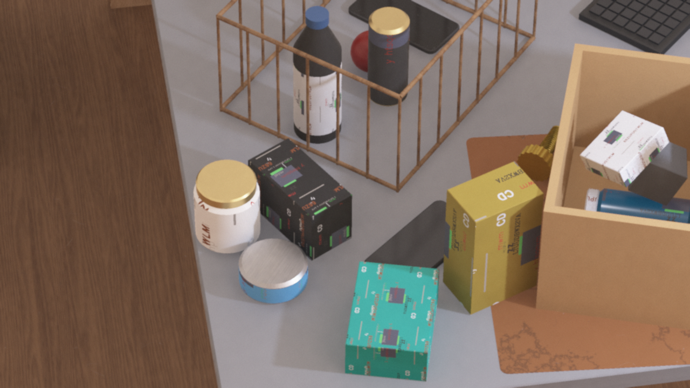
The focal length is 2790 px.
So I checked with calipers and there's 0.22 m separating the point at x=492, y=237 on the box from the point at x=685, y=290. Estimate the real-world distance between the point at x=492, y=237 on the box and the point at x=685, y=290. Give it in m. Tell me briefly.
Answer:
It's 0.22 m.
